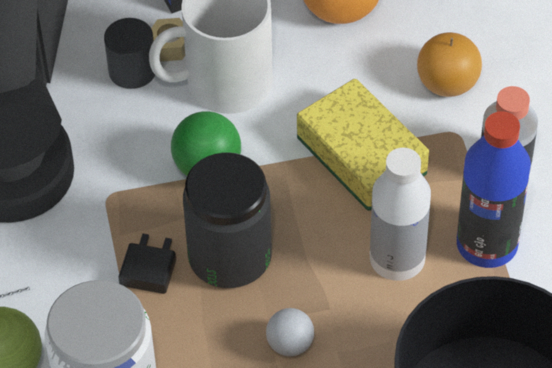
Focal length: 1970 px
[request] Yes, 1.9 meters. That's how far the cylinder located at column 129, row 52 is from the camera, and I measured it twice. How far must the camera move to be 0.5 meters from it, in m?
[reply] 1.4 meters
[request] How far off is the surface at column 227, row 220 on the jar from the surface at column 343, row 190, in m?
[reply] 0.19 meters
